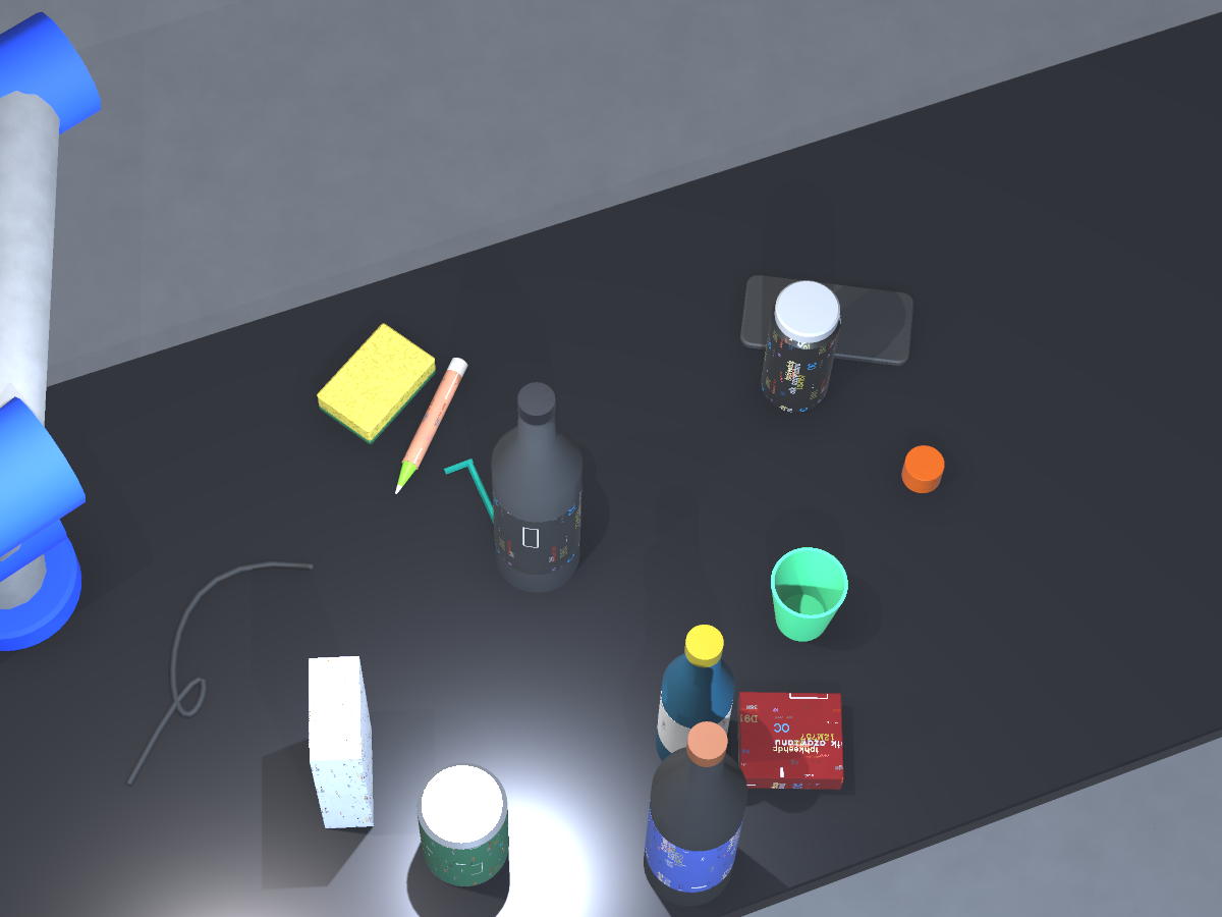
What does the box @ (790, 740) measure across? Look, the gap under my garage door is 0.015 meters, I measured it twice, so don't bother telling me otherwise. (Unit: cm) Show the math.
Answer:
Distance ≈ 227.3 cm
Edges: (738, 740), (841, 740)
Size in pixels = 841 − 738 = 103 px
Focal length ≈ 2650 px
Physical size = distance × size in pixels / focal length = 227.3 × 103 / 2650 = 8.8 cm
